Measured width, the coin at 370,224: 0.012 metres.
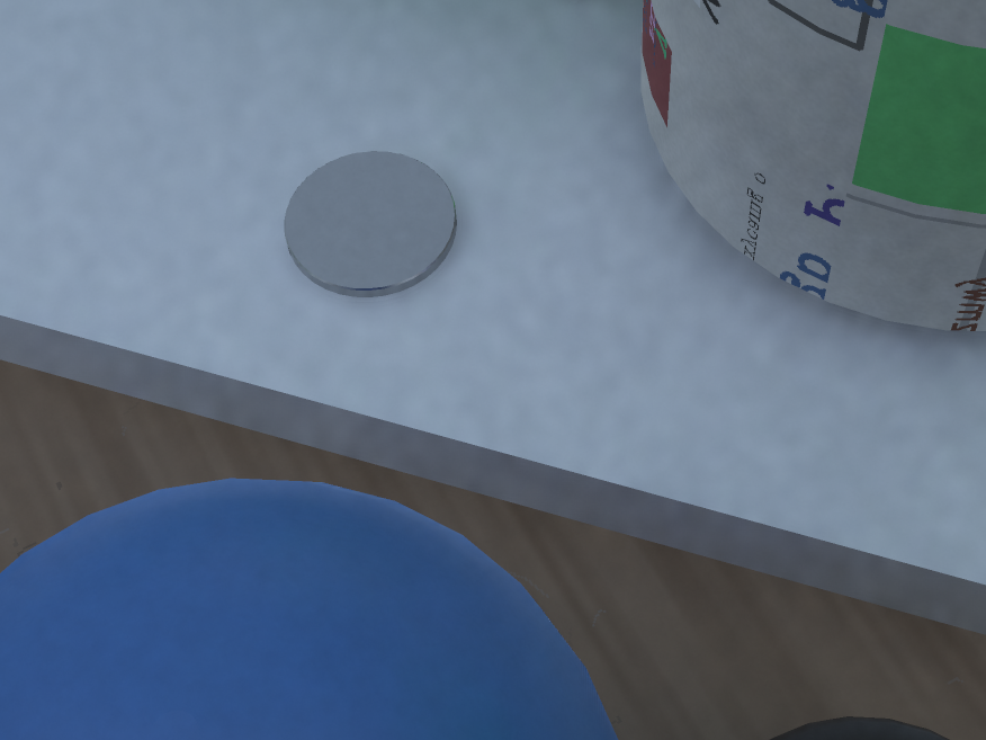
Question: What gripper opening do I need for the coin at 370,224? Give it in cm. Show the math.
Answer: Real size = 1.2 cm, as given
Answer: 1.2 cm
